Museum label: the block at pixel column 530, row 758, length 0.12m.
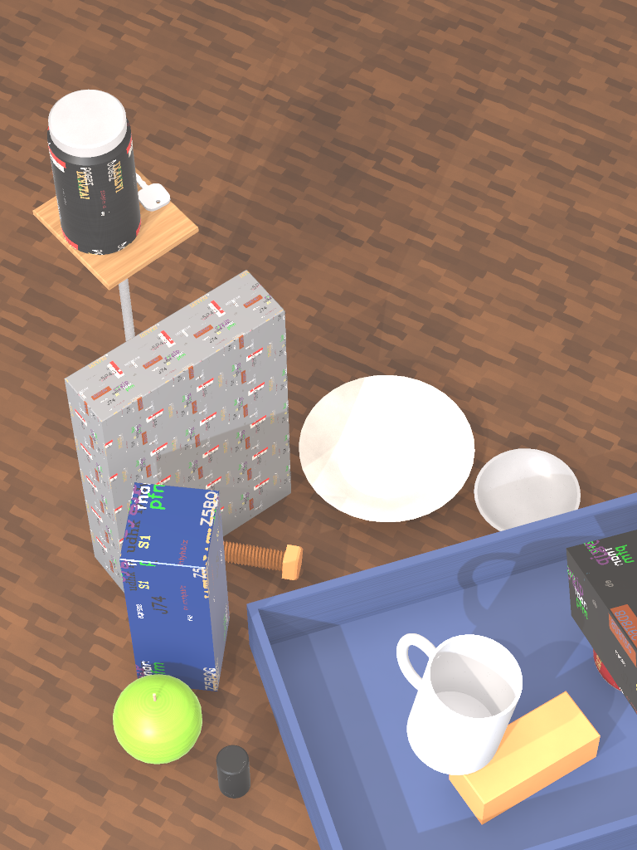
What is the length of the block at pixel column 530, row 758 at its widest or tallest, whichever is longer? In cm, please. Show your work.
Actual span ≈ 12.0 cm (as stated)
There's nothing to calculate: the length is 12.0 cm.
